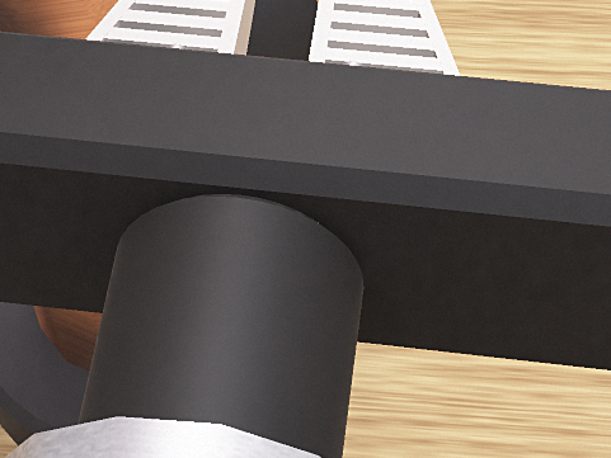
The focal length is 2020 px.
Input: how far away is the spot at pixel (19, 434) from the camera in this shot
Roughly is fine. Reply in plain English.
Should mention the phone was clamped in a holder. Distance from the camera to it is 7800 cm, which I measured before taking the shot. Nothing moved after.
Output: I think there's been a mix-up: it looks like 70 cm, not 7800 cm.
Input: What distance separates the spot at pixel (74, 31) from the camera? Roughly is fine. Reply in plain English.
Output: Estimated at 53 cm.
